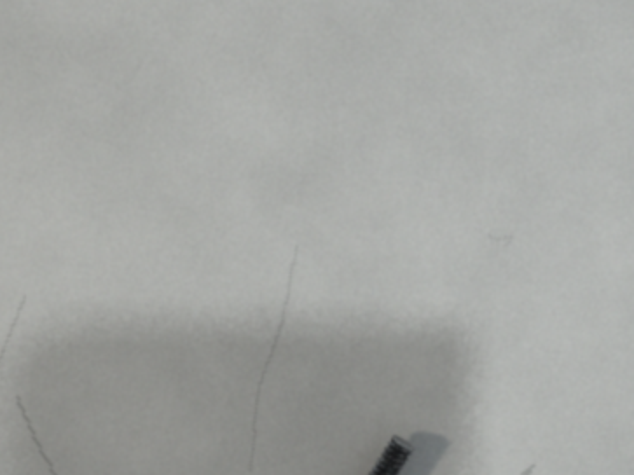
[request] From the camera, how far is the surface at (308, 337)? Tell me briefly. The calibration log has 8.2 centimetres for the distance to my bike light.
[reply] 22.3 centimetres.
